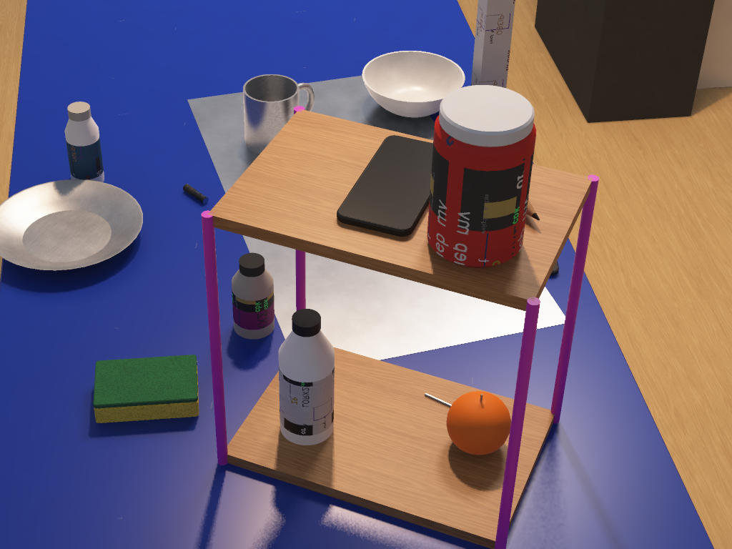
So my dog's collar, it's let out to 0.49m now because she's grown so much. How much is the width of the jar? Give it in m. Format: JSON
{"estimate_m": 0.08}
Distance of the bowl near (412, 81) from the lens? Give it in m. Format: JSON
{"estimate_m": 2.04}
